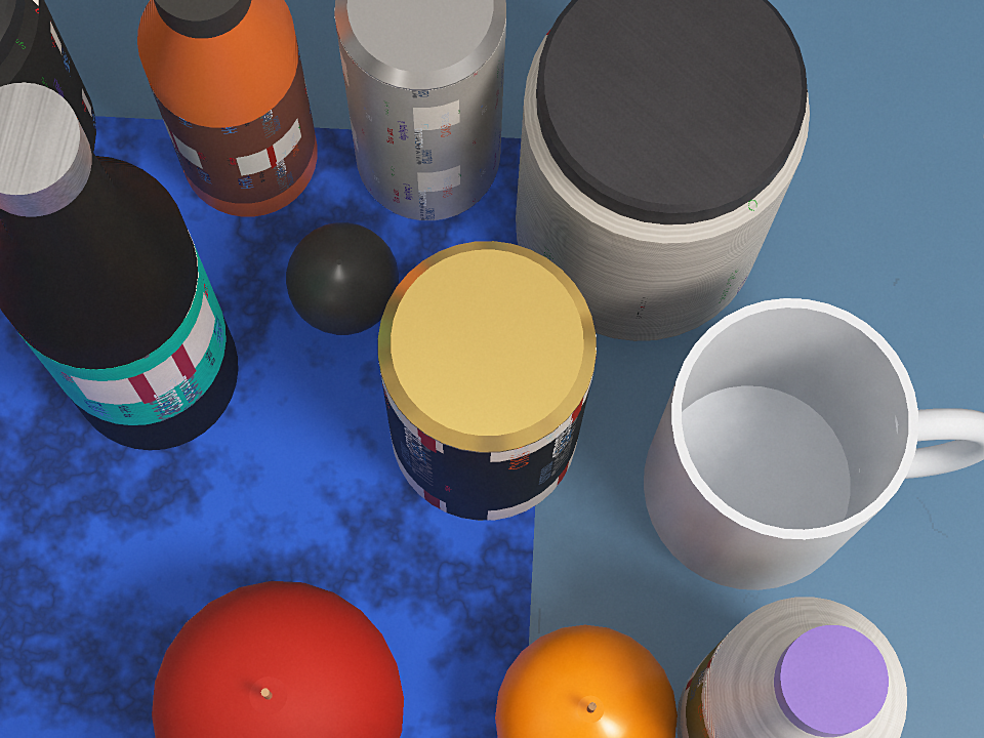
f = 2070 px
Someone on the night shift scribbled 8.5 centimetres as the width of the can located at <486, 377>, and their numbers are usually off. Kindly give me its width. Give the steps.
Distance ≈ 62.1 cm
Edges: (381, 380), (590, 380)
Size in pixels = 590 - 381 = 209 px
Physical size = distance × size in pixels / focal length = 62.1 × 209 / 2070 = 6.3 cm
